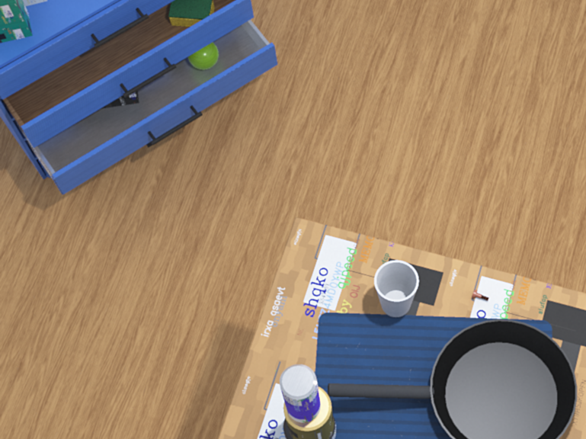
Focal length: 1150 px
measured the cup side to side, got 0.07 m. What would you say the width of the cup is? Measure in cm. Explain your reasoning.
True size = 7.0 cm (from the question)
No estimate is needed, so the answer is 7.0 cm.
